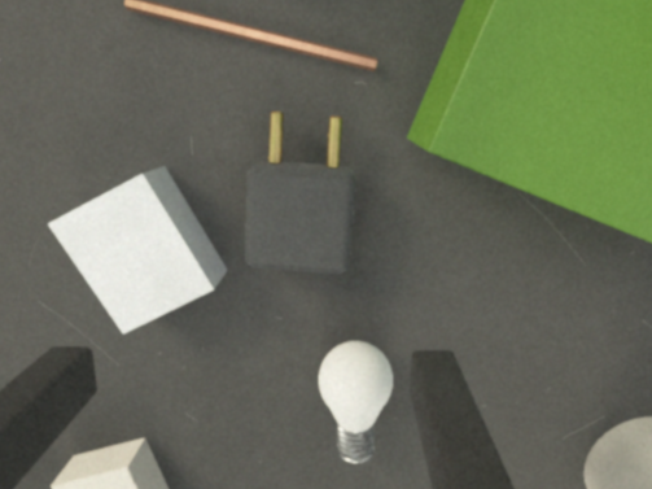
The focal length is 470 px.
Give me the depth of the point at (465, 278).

0.173 meters.

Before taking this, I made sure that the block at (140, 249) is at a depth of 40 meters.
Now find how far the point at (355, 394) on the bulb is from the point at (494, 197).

0.083 meters.

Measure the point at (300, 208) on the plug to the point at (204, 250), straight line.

0.039 meters.

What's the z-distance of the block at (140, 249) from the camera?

About 0.155 meters, going by the photo. Is 40 meters a typo?

